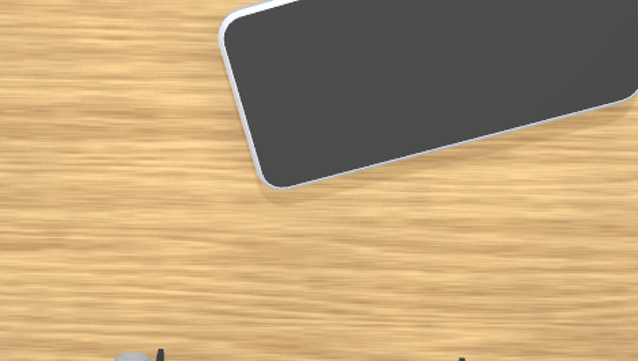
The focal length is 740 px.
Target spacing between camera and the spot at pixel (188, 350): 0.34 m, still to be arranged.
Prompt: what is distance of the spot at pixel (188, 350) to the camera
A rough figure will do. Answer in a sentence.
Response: The spot at pixel (188, 350) has a depth from the camera of 0.31 m.

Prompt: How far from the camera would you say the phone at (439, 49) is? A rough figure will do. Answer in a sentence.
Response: Along the camera's viewing axis, the phone at (439, 49) is 0.26 m out.

